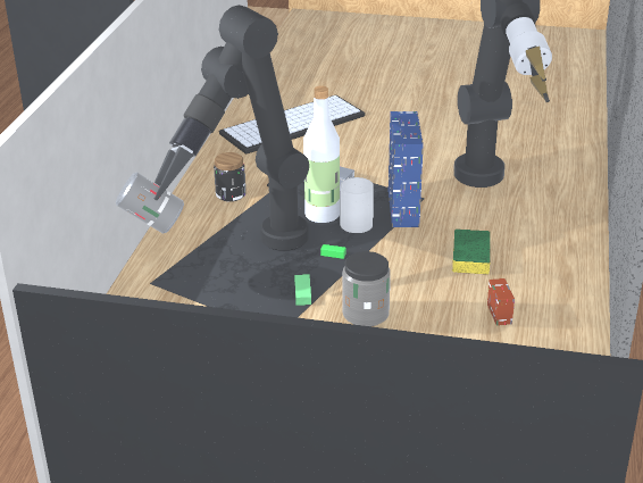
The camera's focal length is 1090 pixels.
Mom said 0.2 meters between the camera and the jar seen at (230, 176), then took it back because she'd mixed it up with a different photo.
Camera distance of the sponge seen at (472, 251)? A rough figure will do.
2.2 meters
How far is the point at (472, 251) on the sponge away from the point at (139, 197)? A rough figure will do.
0.7 meters
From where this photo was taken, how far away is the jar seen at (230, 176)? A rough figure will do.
2.4 meters
